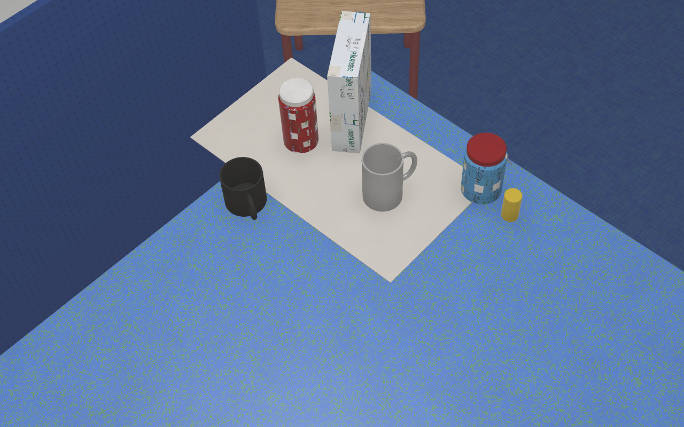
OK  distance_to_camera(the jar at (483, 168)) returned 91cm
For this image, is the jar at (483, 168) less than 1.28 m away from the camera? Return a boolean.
True
